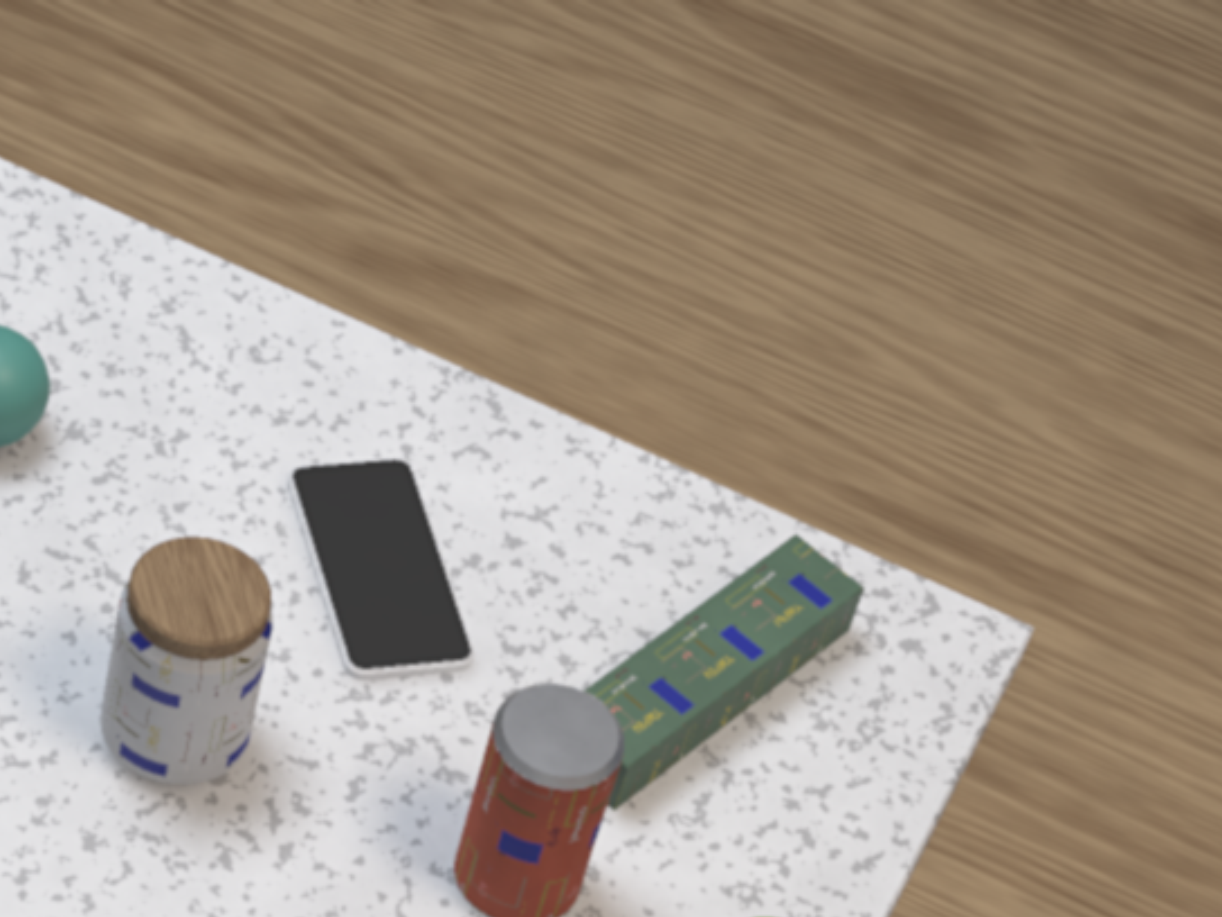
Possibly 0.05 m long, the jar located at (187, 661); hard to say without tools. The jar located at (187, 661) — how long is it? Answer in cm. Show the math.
Depth: about 215.2 cm
Edges: (161, 781), (211, 539)
Apparent size = sqrt((211 - 161)^2 + (781 - 539)^2) = 247 px
Focal length: about 4280 px
True size = depth * apparent size / focal length = 215.2 * 247 / 4280 = 12.4 cm
